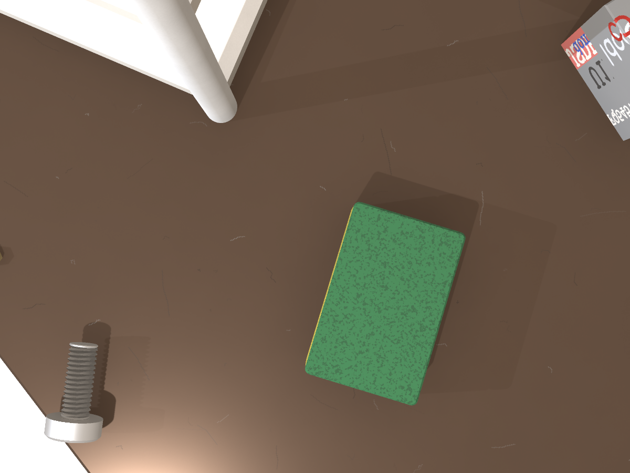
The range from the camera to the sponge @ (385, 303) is 17 inches.
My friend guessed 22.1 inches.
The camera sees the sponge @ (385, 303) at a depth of 17 inches.
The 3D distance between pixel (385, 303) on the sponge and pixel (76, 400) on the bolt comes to 6.9 inches.
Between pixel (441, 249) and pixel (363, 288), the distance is 1.8 inches.
